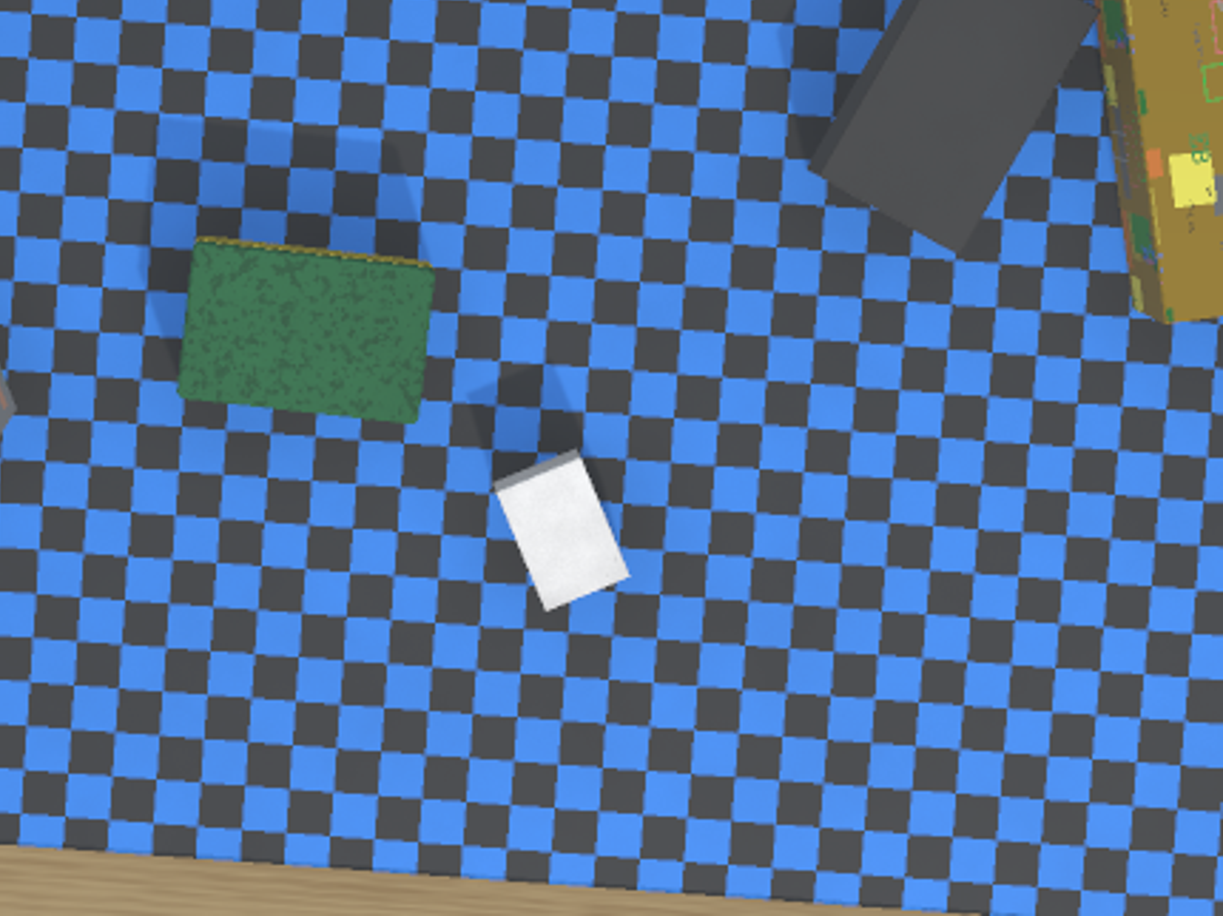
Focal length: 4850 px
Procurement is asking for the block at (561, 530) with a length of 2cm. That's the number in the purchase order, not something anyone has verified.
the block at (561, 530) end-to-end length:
5cm
